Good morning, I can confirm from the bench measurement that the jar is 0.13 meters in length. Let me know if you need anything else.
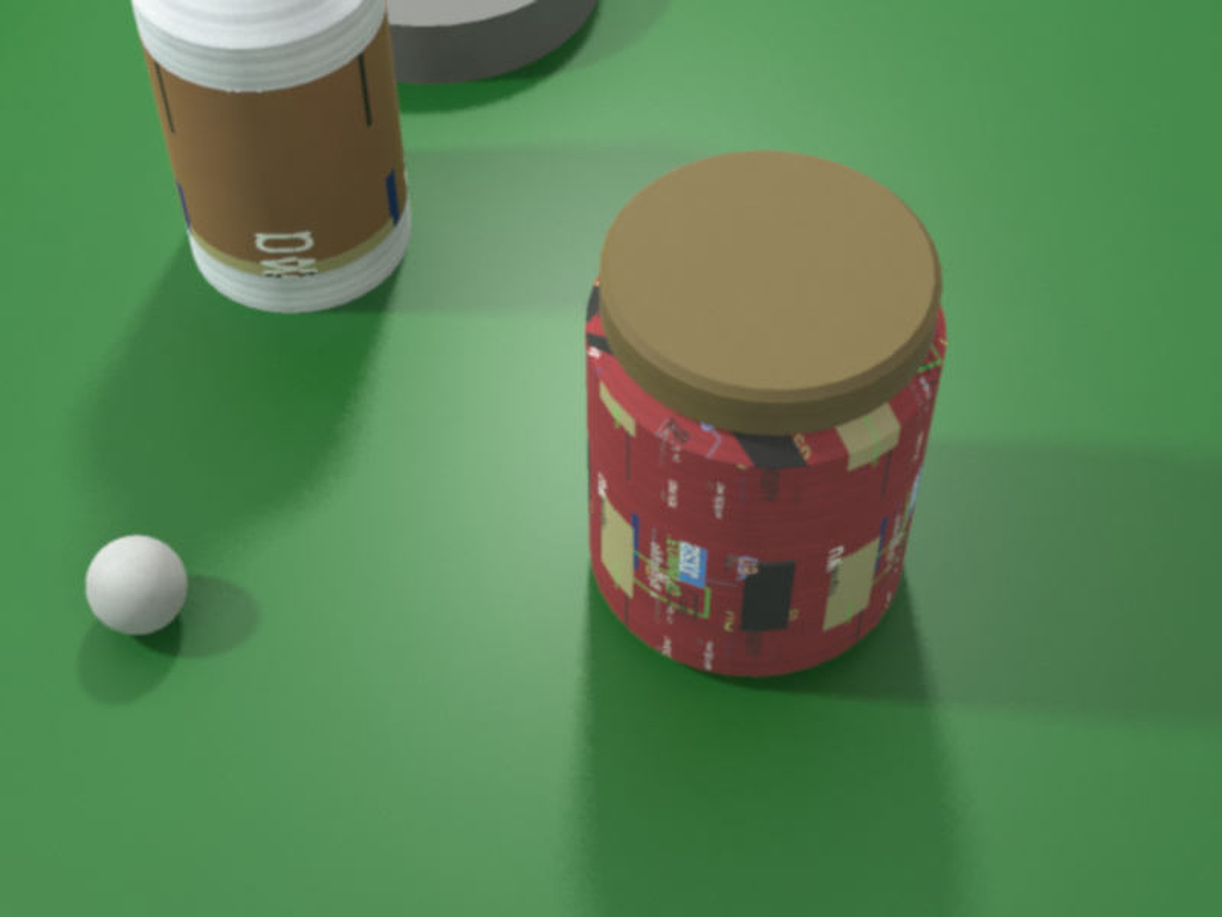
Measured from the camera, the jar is 0.418 meters away.
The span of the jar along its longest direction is 0.13 meters.
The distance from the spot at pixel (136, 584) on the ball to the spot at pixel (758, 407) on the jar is 0.173 meters.
